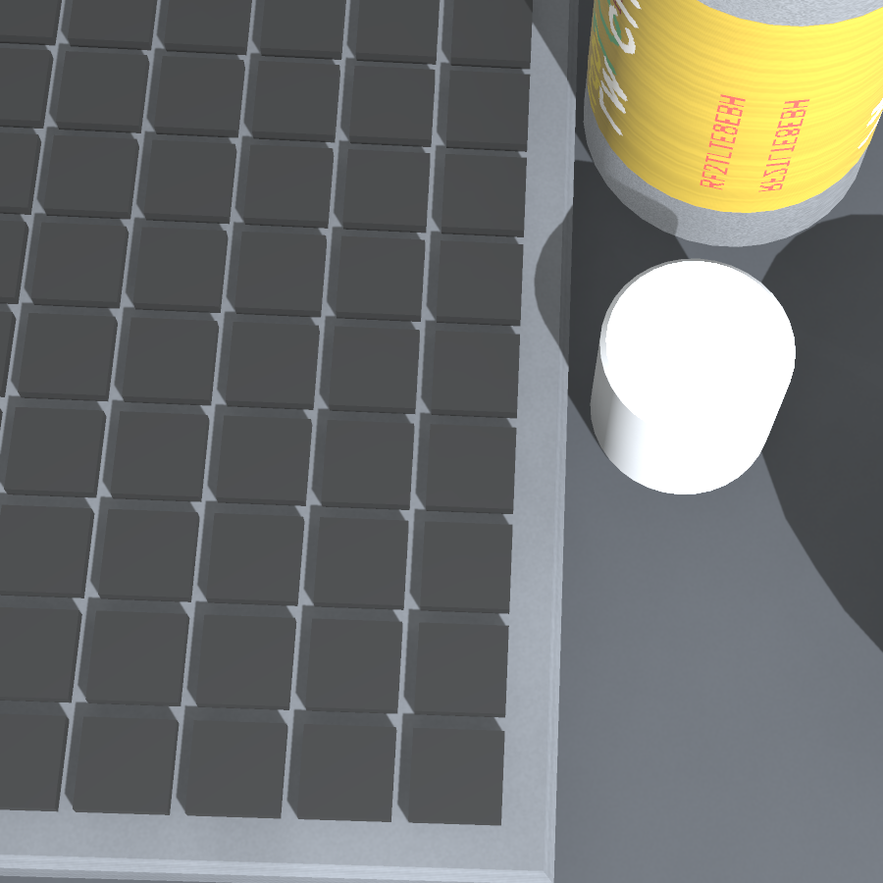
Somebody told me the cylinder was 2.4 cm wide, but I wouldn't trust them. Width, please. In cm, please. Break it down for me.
Depth ≈ 33.9 cm
Opposite edges: (597, 362), (785, 391)
Size in pixels = √((785 − 597)² + (391 − 362)²) = 190 px
Focal length ≈ 1880 px
Physical size = depth × size in pixels / focal length = 33.9 × 190 / 1880 = 3.4 cm
